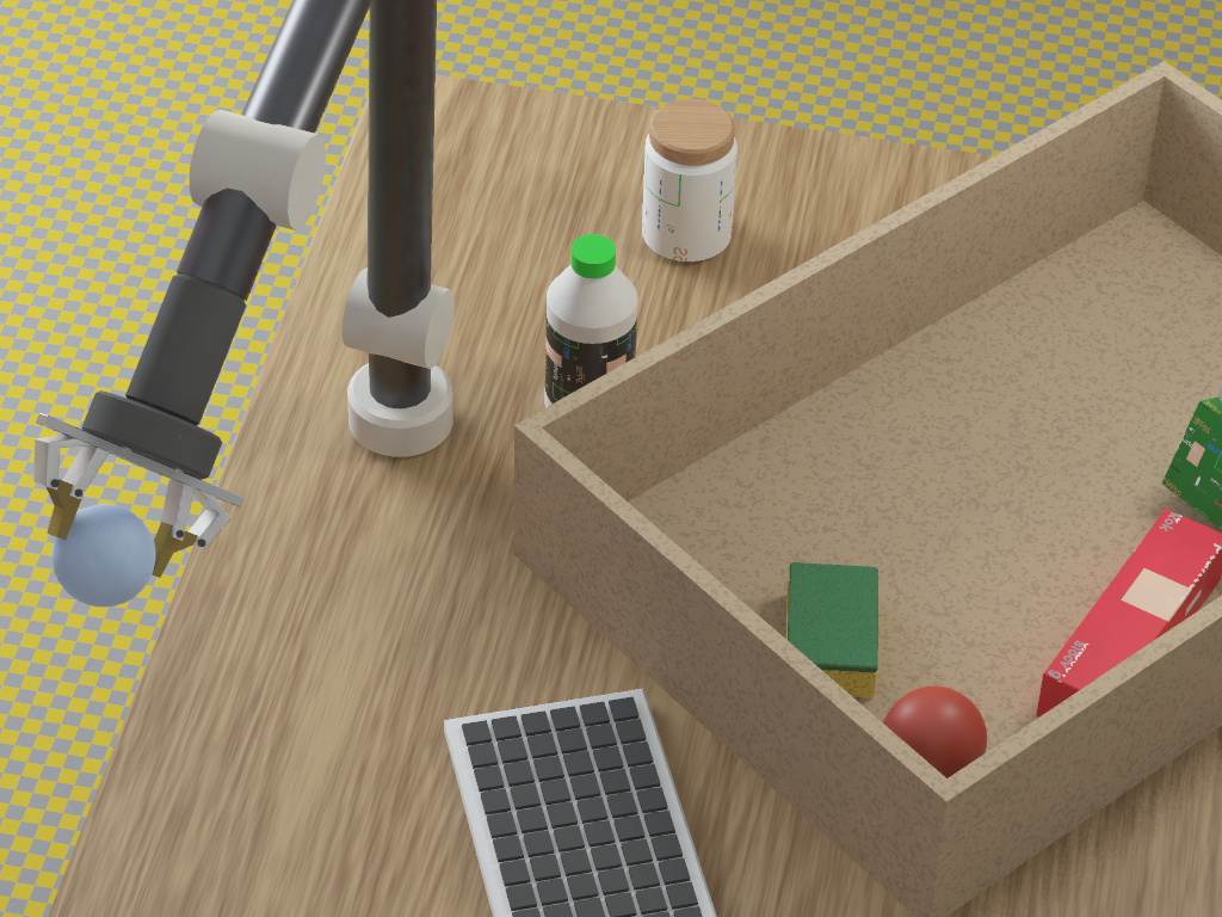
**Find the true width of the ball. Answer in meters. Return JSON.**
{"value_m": 0.05}

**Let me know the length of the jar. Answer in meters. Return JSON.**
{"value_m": 0.12}

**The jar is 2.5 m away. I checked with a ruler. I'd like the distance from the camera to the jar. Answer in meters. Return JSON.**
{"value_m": 2.5}

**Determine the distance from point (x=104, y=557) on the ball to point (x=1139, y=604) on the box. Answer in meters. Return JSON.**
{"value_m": 0.7}

